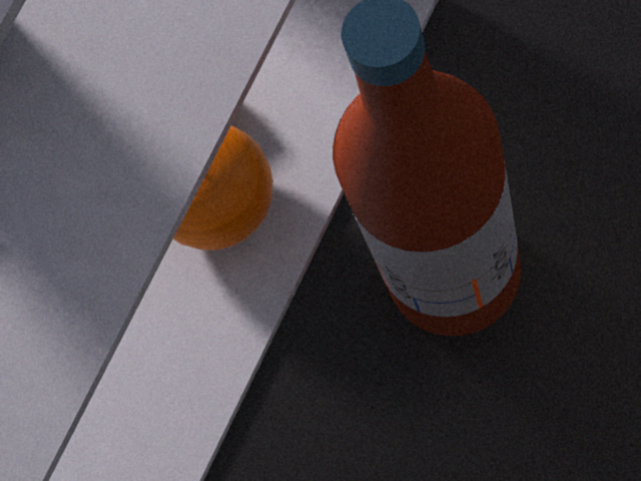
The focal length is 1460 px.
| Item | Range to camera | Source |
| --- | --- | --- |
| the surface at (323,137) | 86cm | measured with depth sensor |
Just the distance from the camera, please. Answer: I'll go with the given 86cm.
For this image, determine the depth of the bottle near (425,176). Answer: 61.9cm.
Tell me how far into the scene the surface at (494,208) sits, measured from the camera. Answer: 67.2cm.
